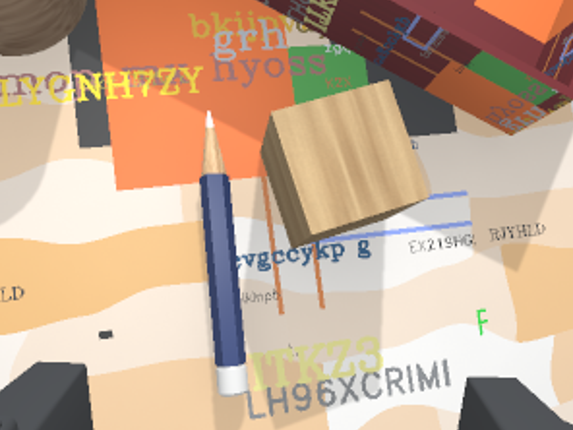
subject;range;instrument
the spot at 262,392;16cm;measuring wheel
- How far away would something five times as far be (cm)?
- 80cm
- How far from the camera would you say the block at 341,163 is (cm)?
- 14cm
